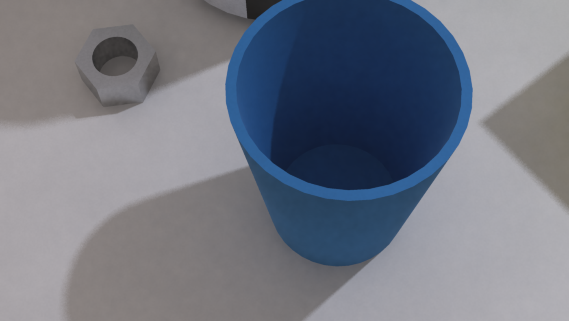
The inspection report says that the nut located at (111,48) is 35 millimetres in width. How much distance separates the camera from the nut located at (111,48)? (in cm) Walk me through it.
Real span: about 3.5 cm (your figure)
Edges: (78, 70), (158, 60)
Span in pixels = sqrt((158 - 78)^2 + (70 - 60)^2) = 81 px
Focal length: about 950 px
Depth = focal length * real span / span in pixels = 950 * 3.5 / 81 = 41.0 cm
